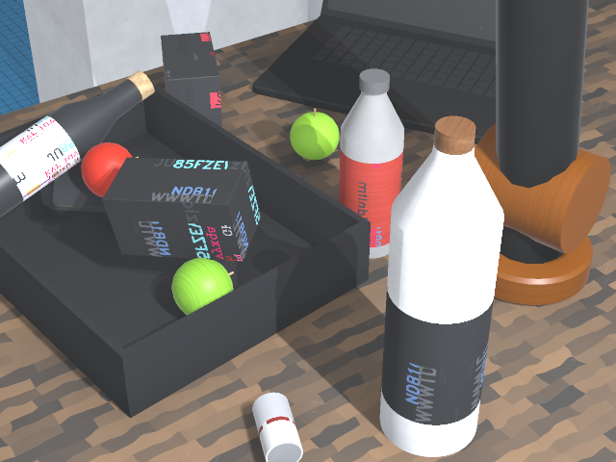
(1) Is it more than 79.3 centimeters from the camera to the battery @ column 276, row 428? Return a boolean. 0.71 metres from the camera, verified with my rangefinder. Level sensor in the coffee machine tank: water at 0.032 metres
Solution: False
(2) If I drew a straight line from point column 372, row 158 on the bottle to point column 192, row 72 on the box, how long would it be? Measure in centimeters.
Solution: 25.3 centimeters
